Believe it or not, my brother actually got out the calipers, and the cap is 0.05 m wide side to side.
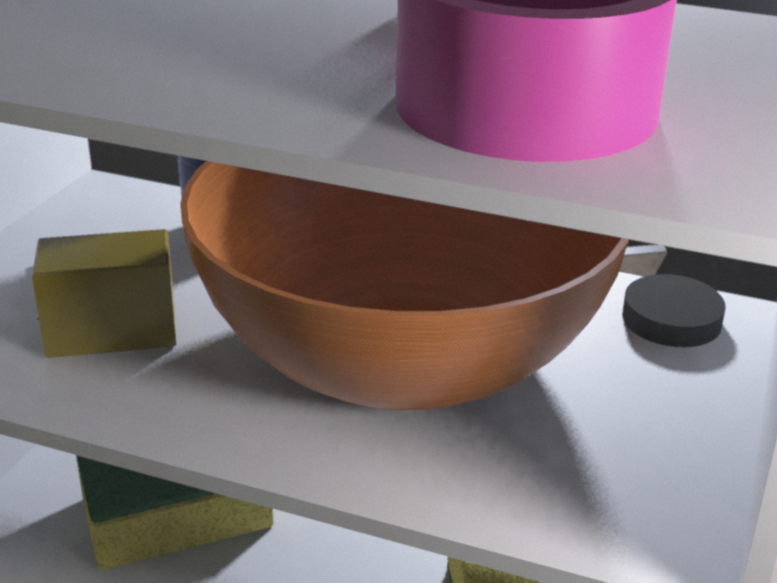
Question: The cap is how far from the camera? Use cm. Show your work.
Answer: Real size = 5.0 cm (your figure)
Edges: (624, 302), (723, 319)
Size in the image = sqrt((723 - 624)^2 + (319 - 302)^2) = 100 px
Focal length: about 1120 px
Depth = focal length * real size / size in the image = 1120 * 5.0 / 100 = 56.0 cm
